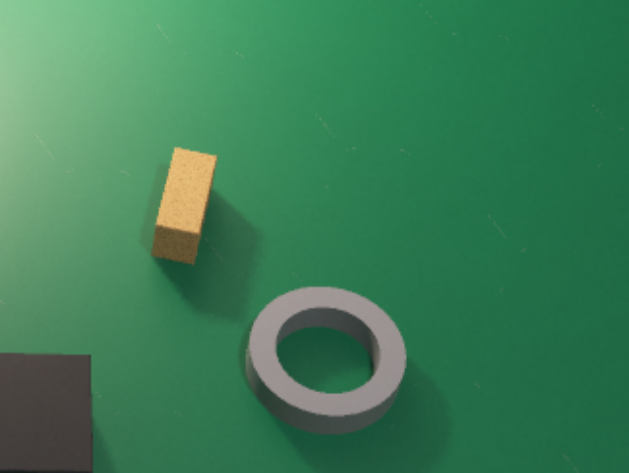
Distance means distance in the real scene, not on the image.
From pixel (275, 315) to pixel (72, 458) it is 0.21m.
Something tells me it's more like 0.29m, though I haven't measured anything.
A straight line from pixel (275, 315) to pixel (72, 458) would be 0.21m long.
